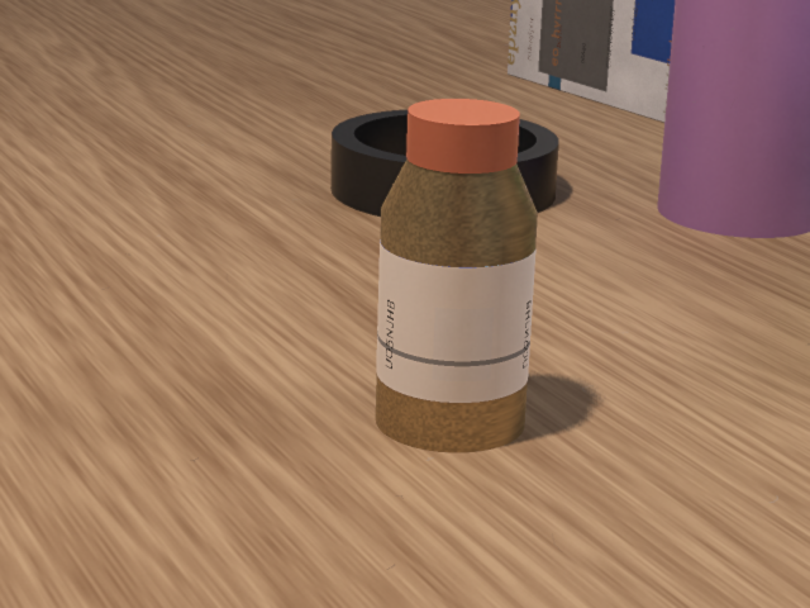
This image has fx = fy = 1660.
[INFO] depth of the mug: 63.4 cm.
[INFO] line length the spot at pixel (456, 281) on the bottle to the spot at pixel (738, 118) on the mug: 23.6 cm.
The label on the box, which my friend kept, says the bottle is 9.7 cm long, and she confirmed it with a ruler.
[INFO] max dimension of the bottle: 9.7 cm.
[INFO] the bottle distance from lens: 44 cm.
